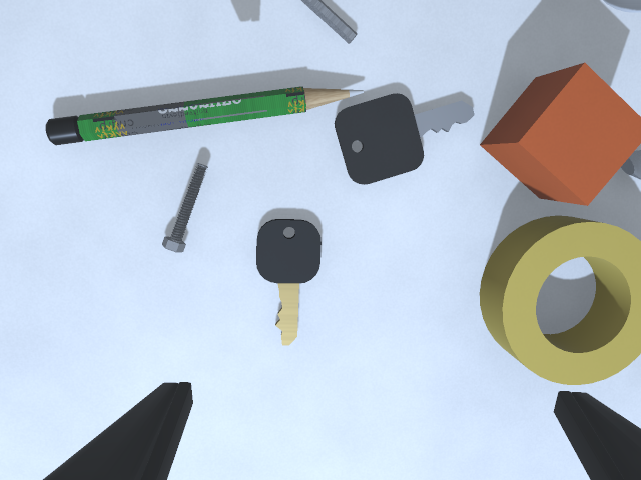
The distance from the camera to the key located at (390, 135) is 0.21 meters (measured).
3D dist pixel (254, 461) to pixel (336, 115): 0.148 meters
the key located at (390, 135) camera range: 0.21 meters
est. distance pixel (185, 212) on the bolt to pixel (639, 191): 0.187 meters
